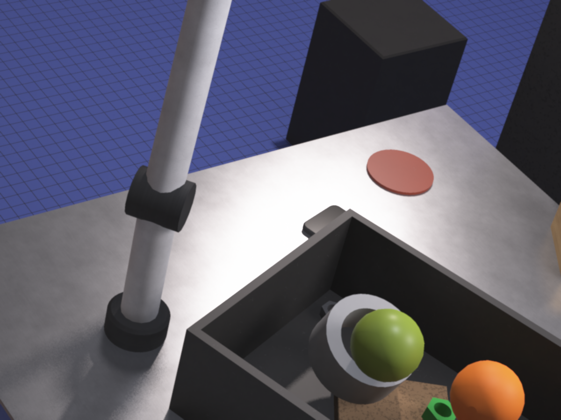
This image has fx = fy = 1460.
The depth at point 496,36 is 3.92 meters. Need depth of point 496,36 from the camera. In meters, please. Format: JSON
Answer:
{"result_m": 3.92}
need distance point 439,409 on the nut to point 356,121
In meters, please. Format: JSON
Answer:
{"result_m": 1.59}
